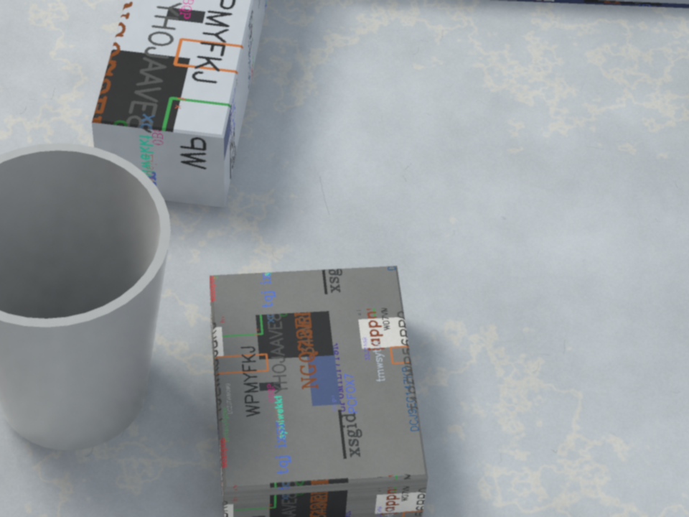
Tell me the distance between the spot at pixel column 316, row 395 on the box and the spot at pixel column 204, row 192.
4.3 in

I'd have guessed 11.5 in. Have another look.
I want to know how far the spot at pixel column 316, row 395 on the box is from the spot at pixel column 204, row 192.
4.3 in

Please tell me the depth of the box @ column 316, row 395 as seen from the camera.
22.8 in

